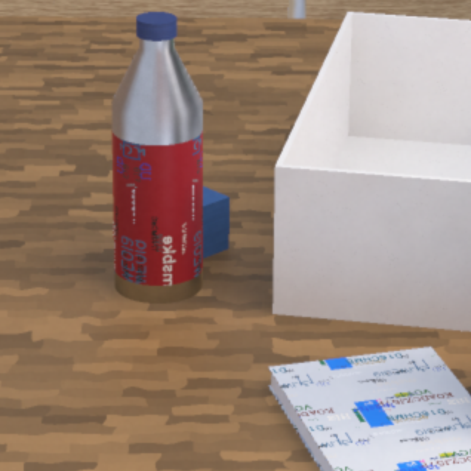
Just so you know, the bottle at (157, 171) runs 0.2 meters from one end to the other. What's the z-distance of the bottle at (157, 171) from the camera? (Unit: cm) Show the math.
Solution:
True span ≈ 20.0 cm, as given
Endpoints: (157, 12), (157, 302)
Span in pixels = 302 − 12 = 290 px
Focal length ≈ 2100 px
Depth = focal length × true span / span in pixels = 2100 × 20.0 / 290 = 144.8 cm
